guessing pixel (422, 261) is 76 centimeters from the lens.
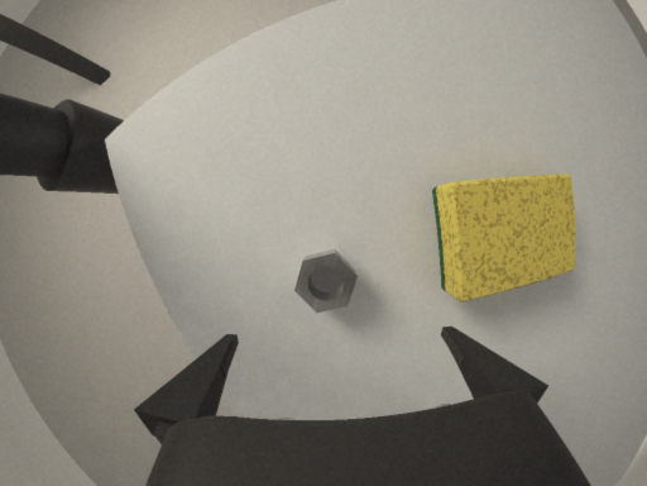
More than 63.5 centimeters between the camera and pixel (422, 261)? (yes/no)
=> No
